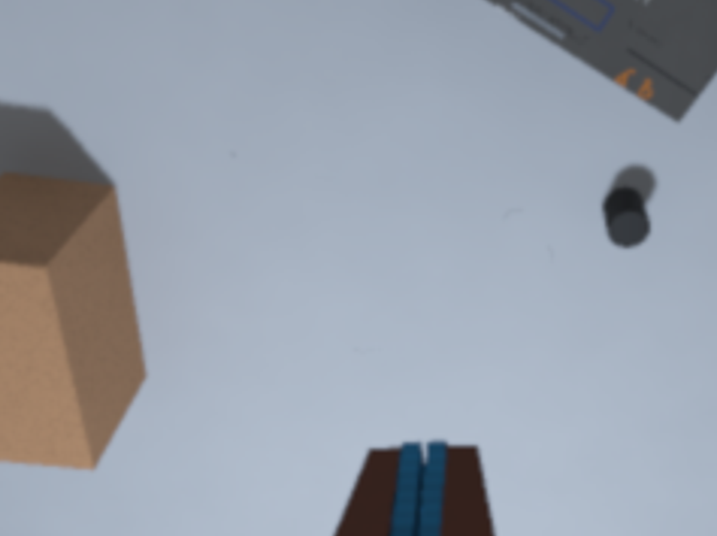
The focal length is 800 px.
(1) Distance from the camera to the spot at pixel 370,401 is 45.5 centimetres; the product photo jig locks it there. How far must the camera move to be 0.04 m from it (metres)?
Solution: 0.415 m
